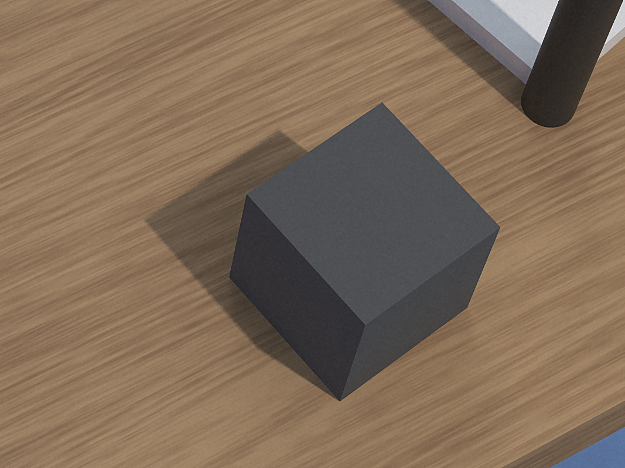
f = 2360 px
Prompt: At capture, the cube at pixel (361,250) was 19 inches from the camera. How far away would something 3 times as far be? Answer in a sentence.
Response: That comes to 57 inches.

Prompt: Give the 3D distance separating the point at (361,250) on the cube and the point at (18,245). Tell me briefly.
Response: Straight line: 3.2 inches.

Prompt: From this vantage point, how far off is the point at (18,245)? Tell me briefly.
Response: 20.3 inches.

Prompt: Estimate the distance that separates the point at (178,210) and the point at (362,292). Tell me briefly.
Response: Straight line: 2.5 inches.

